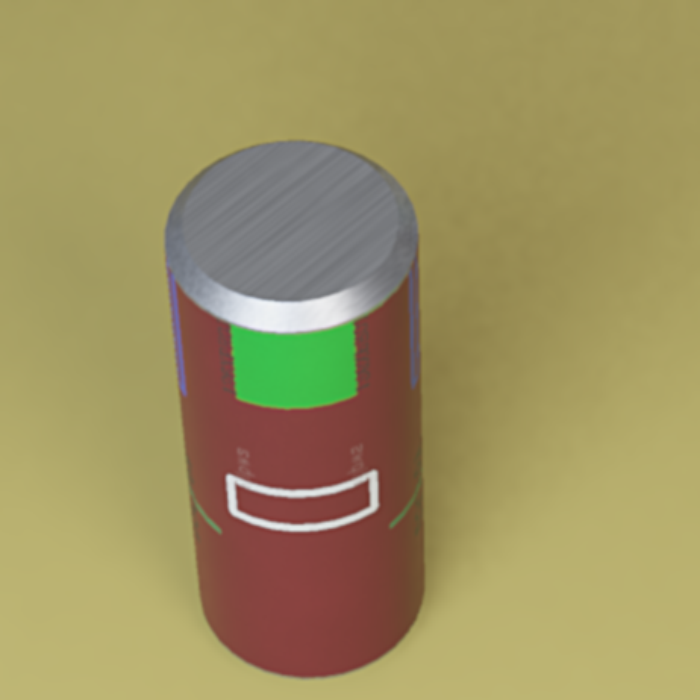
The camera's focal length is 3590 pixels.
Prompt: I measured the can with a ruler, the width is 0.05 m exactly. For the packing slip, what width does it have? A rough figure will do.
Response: 0.05 m

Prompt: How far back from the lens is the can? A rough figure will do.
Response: 0.72 m

